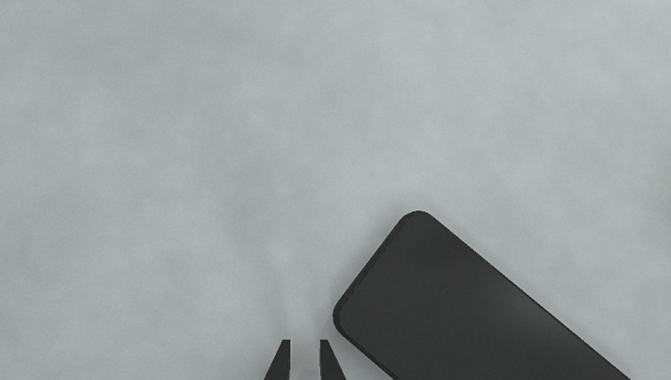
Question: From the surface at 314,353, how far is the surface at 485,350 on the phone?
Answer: about 8 cm

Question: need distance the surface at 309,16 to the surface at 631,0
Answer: about 22 cm

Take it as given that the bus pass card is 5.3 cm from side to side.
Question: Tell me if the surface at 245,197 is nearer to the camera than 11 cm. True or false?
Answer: false

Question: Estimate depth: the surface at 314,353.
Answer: about 15.1 cm

